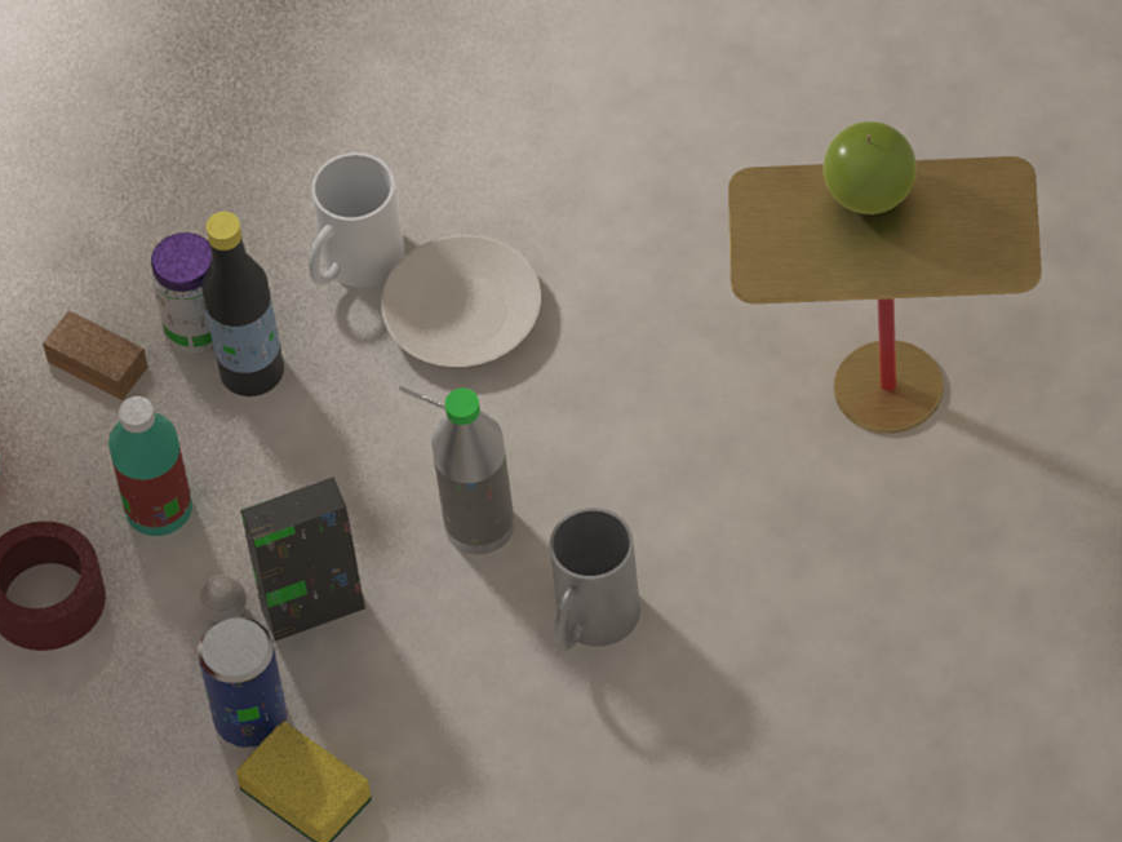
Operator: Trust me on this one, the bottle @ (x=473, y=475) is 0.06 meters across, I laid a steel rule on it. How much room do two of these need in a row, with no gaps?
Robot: That would be 0.12 meters.
